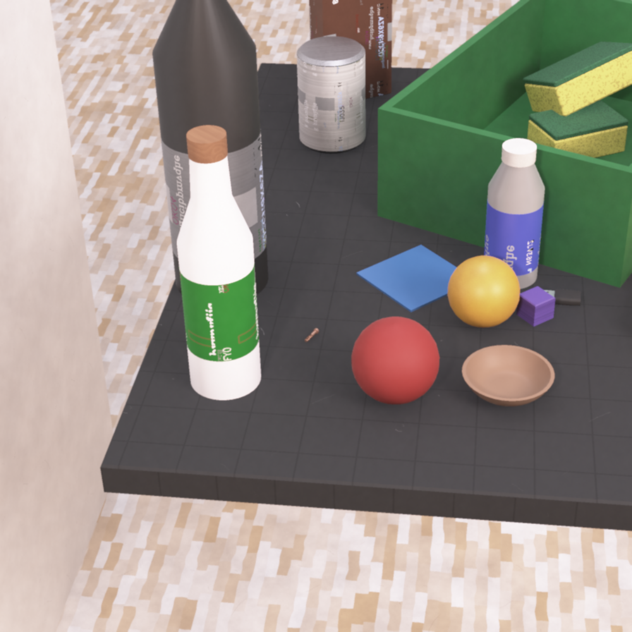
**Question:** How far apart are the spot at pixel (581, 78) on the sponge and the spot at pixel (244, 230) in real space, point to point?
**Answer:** 0.546 meters

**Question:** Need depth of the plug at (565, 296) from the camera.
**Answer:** 1.181 meters

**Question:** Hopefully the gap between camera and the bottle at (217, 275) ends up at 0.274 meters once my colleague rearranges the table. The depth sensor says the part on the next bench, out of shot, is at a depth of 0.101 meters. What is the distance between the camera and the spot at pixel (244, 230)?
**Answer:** 1.014 meters

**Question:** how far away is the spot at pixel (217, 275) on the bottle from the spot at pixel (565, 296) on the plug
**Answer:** 0.348 meters

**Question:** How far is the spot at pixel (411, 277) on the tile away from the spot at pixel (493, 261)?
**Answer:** 0.113 meters

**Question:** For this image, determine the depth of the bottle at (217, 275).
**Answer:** 1.011 meters

